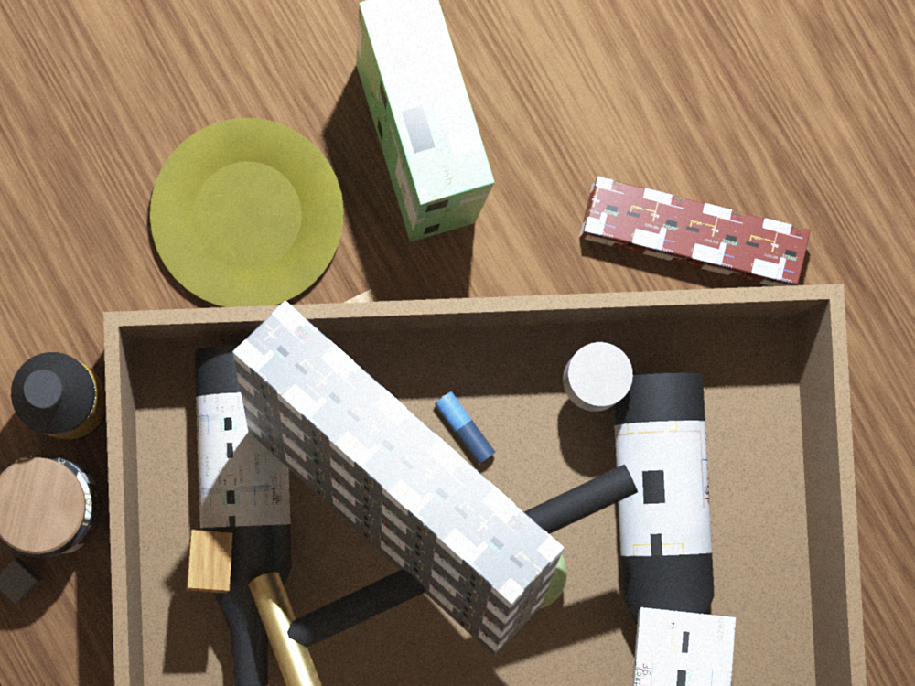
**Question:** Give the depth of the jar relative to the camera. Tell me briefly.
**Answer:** About 5.2ft.

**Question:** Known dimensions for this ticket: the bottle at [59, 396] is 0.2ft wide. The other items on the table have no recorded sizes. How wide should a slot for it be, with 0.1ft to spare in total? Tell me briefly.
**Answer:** That would be 0.3ft.

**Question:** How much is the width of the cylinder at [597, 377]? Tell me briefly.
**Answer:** 0.2ft wide.

